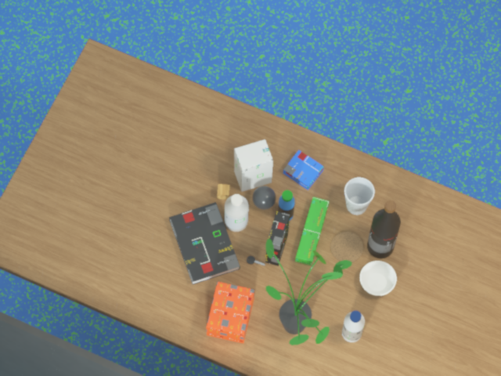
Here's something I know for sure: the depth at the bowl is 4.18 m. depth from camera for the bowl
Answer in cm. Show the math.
Distance = 418.0 cm (from the question)
Answer: 418.0 cm
